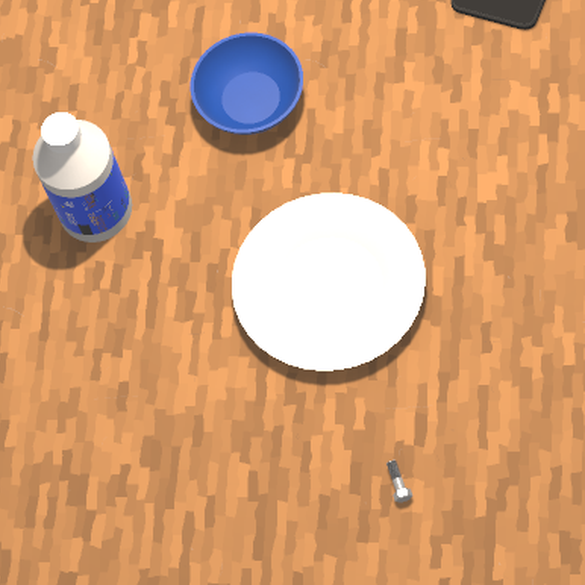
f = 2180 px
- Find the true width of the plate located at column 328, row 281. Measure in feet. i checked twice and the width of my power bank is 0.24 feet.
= 0.5
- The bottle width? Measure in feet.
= 0.2
